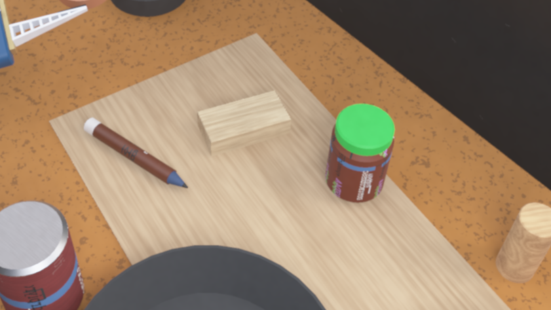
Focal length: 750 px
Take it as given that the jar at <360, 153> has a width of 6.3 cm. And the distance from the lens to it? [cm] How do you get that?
Real size = 6.3 cm (as stated)
Edge pixels: (329, 145), (389, 160)
Size in pixels = √((389 − 329)² + (160 − 145)²) = 62 px
Distance = focal length × real size ÷ size in pixels = 750 × 6.3 ÷ 62 = 76.2 cm
